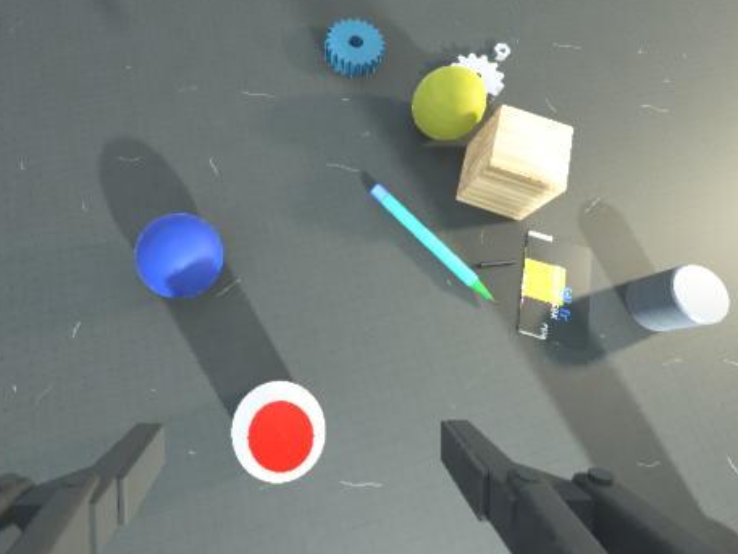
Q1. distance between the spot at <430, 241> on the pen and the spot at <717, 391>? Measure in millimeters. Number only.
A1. 241

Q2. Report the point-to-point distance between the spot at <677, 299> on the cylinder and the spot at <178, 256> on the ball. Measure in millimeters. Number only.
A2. 338

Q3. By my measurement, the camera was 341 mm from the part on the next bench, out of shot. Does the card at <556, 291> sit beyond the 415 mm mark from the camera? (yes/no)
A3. No.

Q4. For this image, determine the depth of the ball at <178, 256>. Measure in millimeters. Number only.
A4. 230

